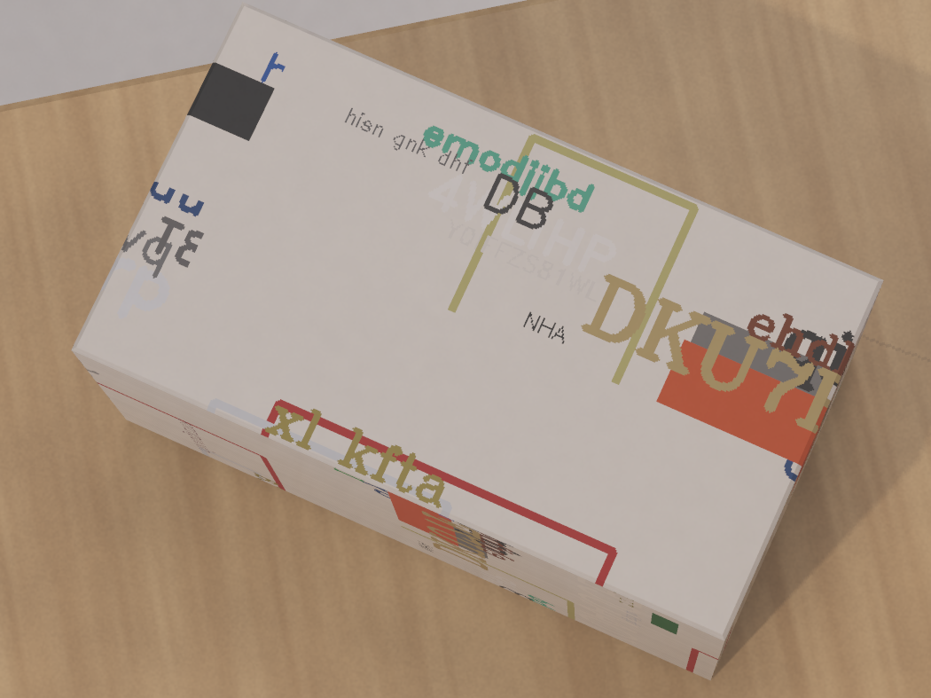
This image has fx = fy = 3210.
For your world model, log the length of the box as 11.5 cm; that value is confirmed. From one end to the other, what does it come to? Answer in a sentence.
It's 11.5 cm long.
